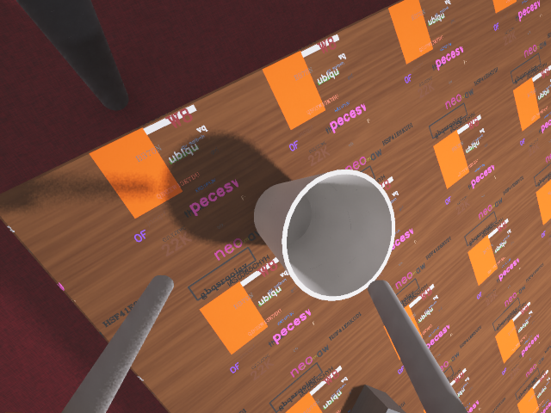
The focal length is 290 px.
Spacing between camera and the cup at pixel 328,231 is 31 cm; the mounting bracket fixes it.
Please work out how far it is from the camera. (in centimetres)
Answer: 31 cm
